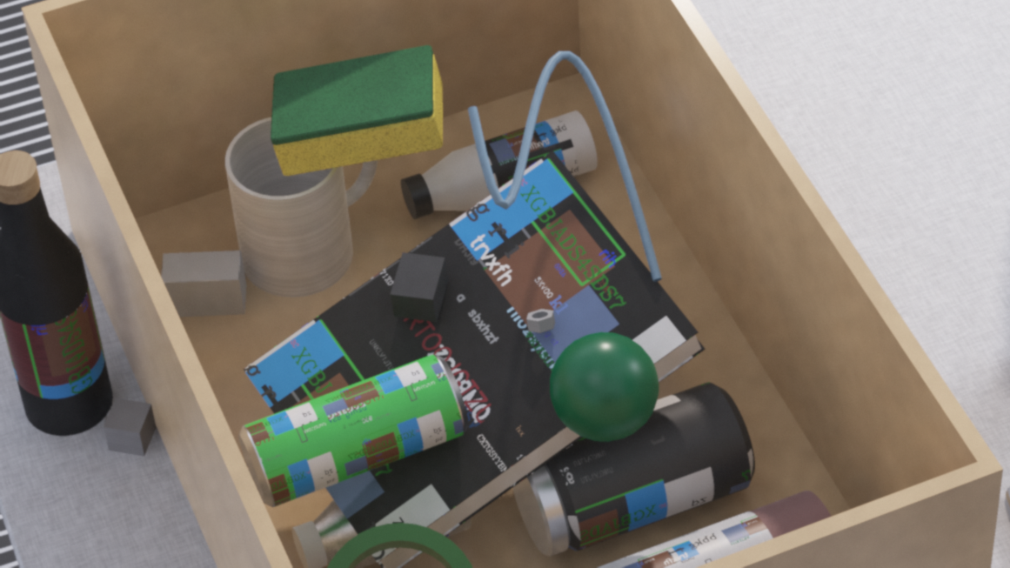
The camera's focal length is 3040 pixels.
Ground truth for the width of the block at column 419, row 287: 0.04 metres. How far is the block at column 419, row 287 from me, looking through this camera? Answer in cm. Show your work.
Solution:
Actual size ≈ 4.0 cm (your figure)
Endpoints: (393, 284), (444, 290)
Apparent size = √((444 - 393)² + (290 - 284)²) = 51 px
Depth = focal length × actual size / apparent size = 3040 × 4.0 / 51 = 238.4 cm
